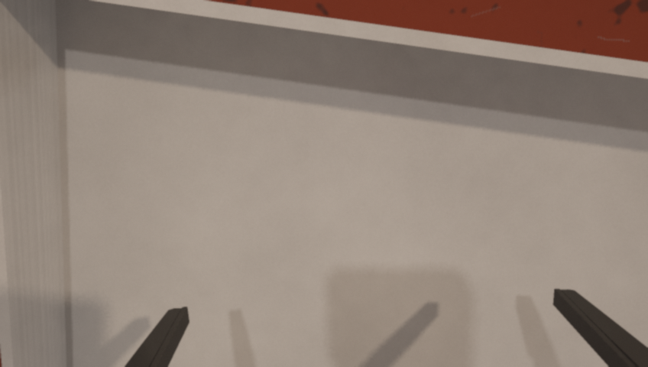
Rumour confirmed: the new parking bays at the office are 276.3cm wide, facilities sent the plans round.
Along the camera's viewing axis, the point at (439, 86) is 16.9cm out.
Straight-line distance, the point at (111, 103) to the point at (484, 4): 13.2cm.
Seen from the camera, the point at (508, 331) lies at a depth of 19.5cm.
